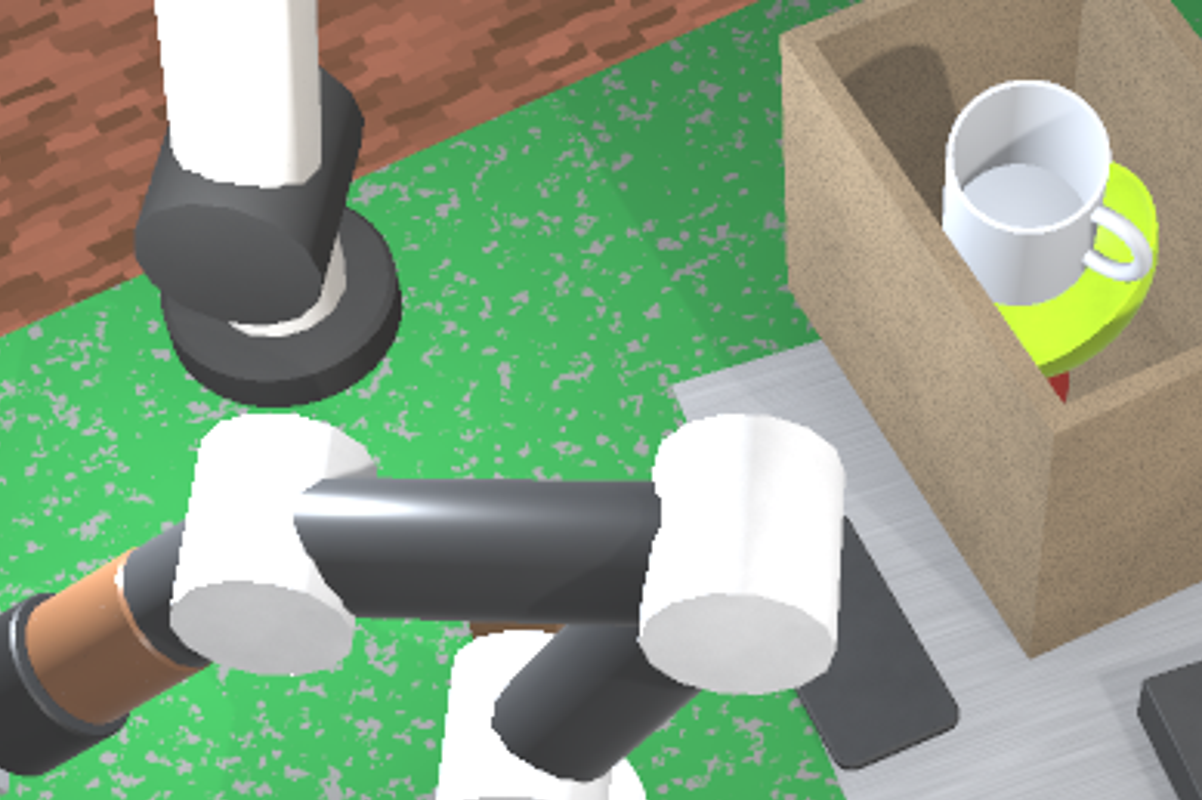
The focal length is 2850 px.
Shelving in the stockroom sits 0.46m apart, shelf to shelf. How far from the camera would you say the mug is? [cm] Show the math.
Actual span ≈ 9.5 cm
Opposite edges: (944, 230), (1108, 166)
Span in pixels = √((1108 - 944)² + (230 - 166)²) = 176 px
Depth = focal length · actual span / span in pixels = 2850 · 9.5 / 176 = 153.8 cm
